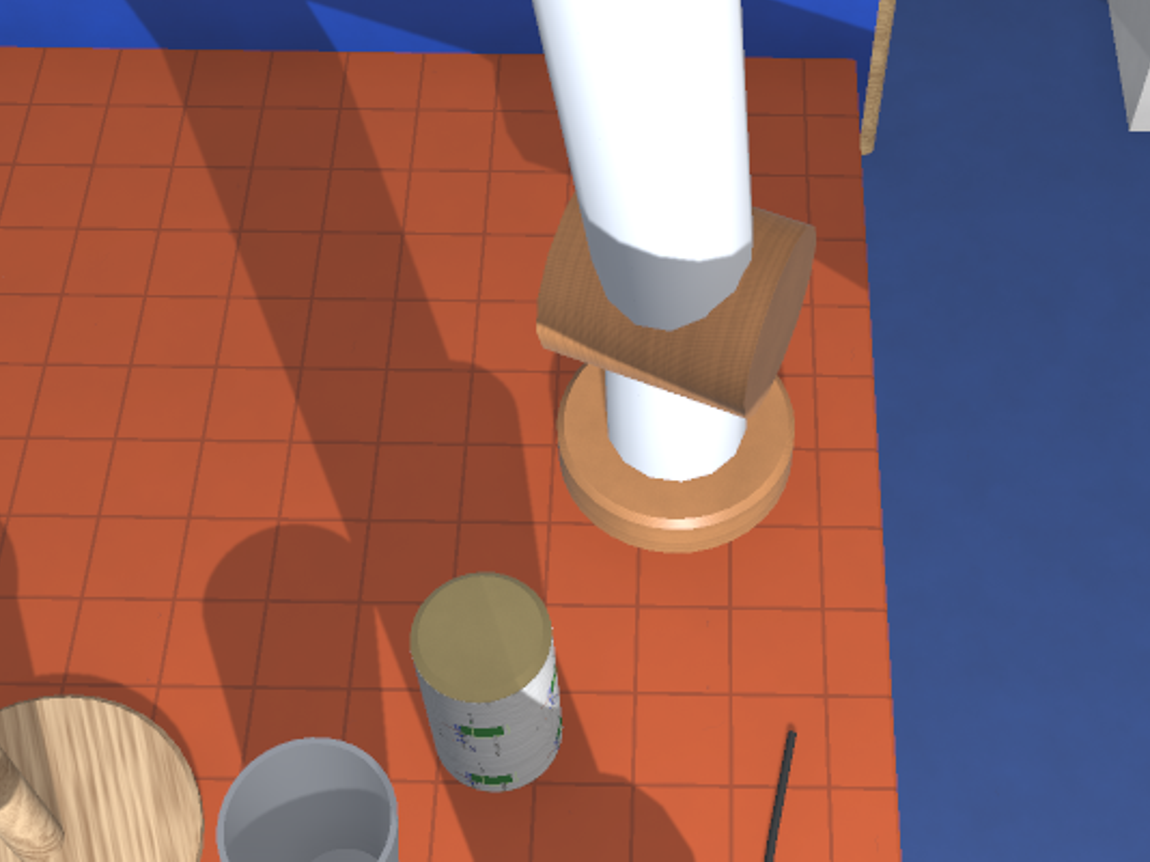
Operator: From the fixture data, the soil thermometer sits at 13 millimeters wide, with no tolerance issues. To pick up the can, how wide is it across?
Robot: approximately 61 millimeters
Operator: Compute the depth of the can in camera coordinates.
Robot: approximately 846 millimeters
